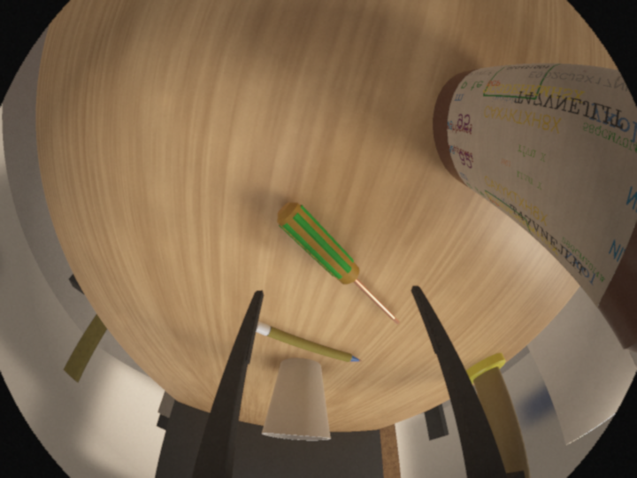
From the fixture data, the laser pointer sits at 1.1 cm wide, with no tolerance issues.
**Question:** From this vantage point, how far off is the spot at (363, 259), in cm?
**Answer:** 13.1 cm

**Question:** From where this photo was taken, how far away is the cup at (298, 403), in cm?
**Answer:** 15.6 cm

